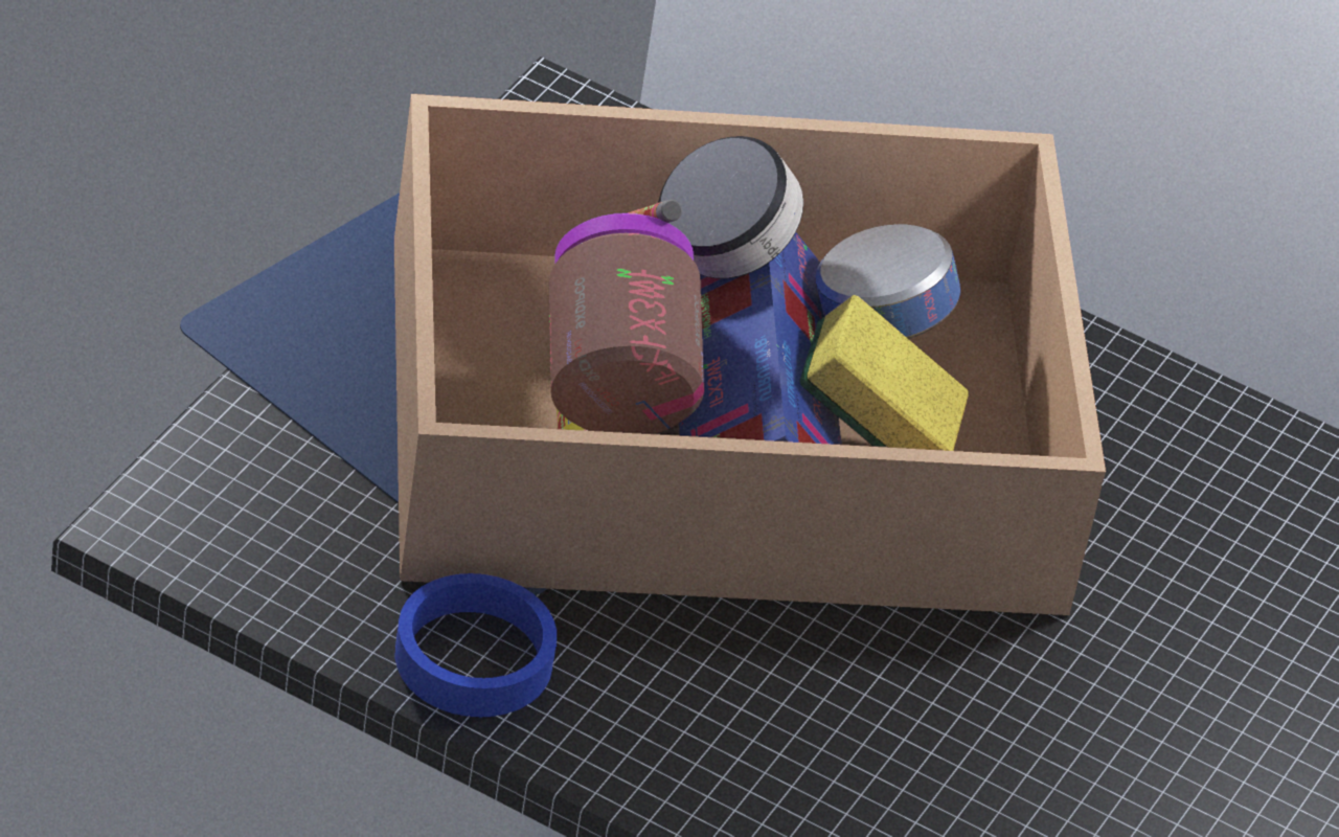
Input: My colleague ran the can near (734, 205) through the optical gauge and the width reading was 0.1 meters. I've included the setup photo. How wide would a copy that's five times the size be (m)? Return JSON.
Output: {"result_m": 0.5}
